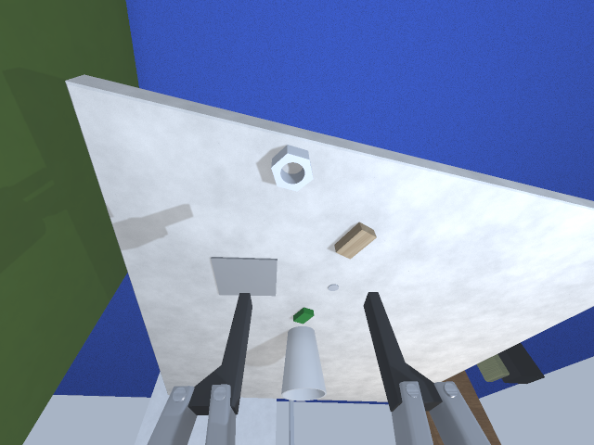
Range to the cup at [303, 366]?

approx. 44 cm

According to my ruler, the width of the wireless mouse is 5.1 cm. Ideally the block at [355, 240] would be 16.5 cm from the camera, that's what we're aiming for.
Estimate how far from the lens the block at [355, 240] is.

approx. 31.7 cm

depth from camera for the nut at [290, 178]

approx. 25.8 cm

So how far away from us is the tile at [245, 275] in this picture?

approx. 38 cm

